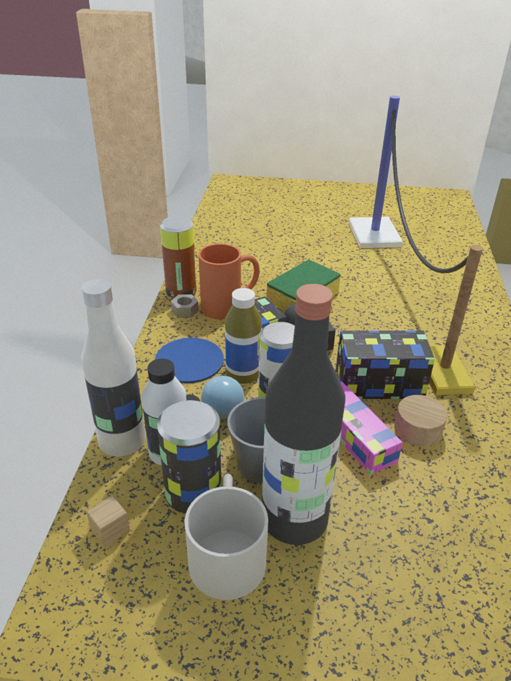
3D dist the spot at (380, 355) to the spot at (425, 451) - 14 cm
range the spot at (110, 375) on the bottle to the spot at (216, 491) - 18 cm
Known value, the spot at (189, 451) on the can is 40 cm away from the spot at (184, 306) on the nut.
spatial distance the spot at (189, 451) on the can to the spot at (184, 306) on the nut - 40 cm
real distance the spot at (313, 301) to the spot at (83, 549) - 38 cm
